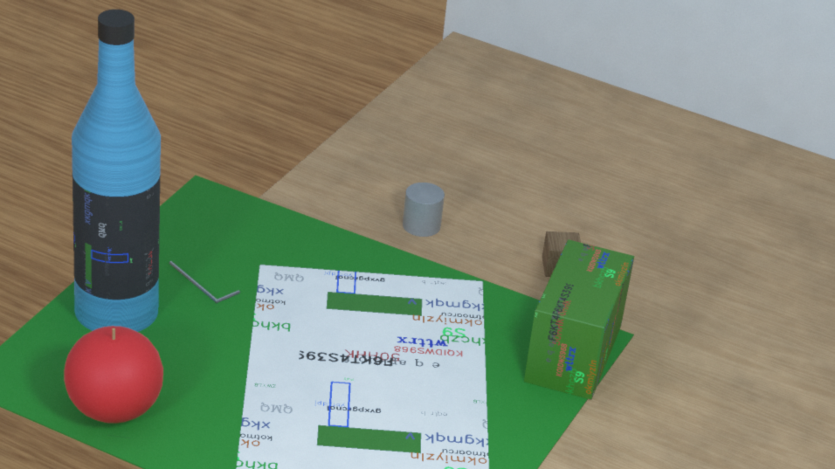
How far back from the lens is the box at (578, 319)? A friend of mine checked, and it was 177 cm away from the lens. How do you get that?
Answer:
Distance from the camera ≈ 177.0 cm (as stated)
So the depth is 177.0 cm.
